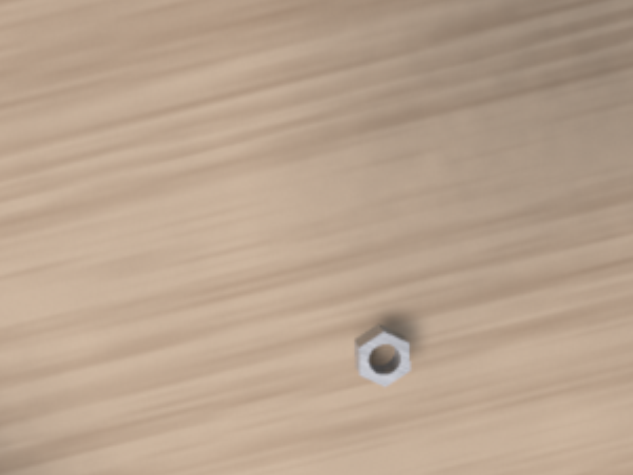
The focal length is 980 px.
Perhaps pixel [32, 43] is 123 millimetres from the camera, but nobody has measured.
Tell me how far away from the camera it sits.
about 226 millimetres
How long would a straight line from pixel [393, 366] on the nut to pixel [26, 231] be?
about 98 millimetres
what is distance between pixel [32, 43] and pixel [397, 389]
about 126 millimetres
